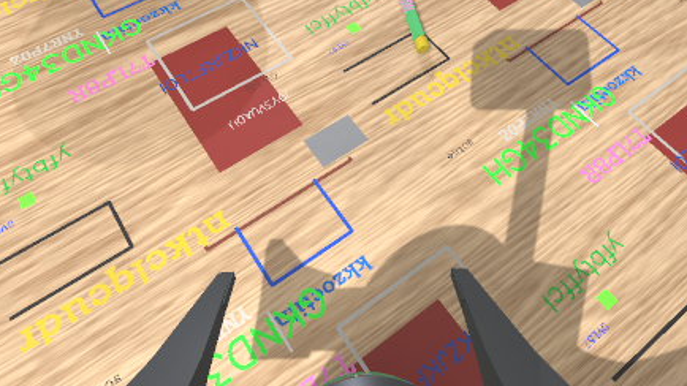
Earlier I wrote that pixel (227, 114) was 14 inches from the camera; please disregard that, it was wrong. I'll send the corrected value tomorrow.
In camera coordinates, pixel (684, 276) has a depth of 8 inches.
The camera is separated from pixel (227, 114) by 9 inches.
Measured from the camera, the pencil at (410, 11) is 10 inches away.
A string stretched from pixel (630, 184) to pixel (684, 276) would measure 2 inches.
